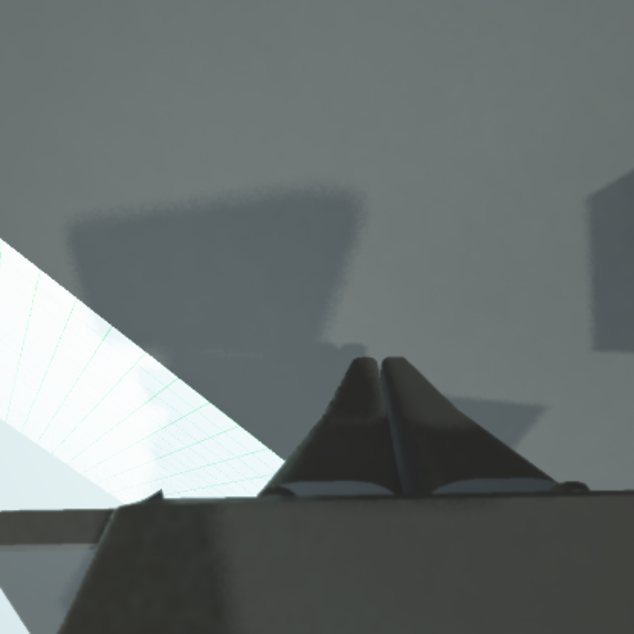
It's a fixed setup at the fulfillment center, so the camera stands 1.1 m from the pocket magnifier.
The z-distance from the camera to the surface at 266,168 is 0.1 m.
